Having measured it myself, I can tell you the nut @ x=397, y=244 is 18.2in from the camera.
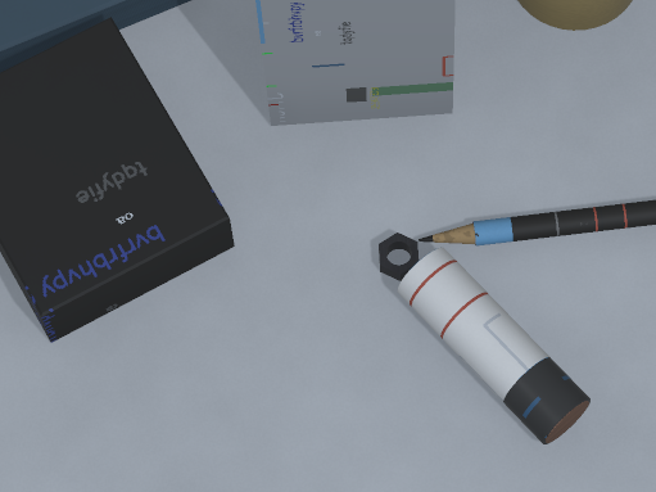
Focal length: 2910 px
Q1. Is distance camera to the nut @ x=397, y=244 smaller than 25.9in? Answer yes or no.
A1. yes

